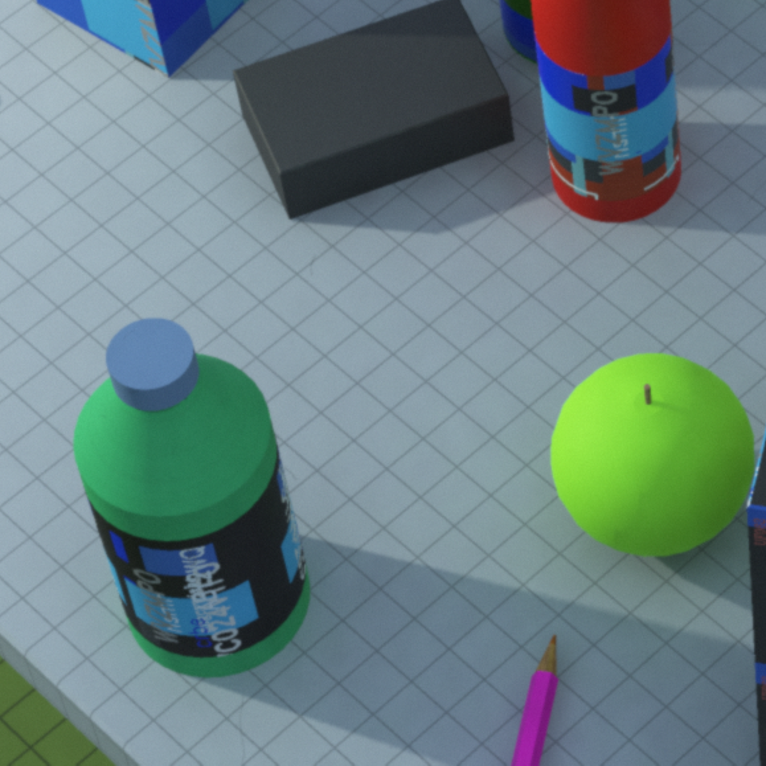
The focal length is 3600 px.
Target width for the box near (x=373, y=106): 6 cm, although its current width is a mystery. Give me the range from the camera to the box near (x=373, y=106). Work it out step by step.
Real size ≈ 6.7 cm
Endpoints: (349, 31), (402, 180)
Size in pixels = √((402 − 349)² + (180 − 31)²) = 158 px
Distance = focal length × real size ÷ size in pixels = 3600 × 6.7 ÷ 158 = 152.7 cm
